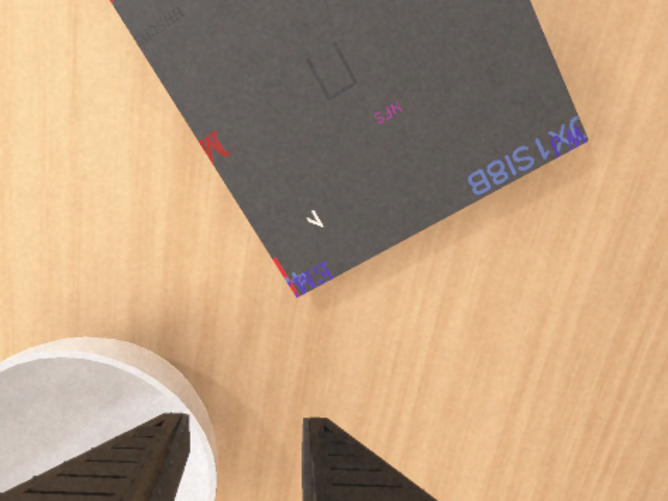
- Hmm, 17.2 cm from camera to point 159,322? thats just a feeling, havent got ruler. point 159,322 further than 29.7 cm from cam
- No.
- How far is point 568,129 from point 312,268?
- 12.1 cm.
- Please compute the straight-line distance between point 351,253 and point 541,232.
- 9.2 cm.
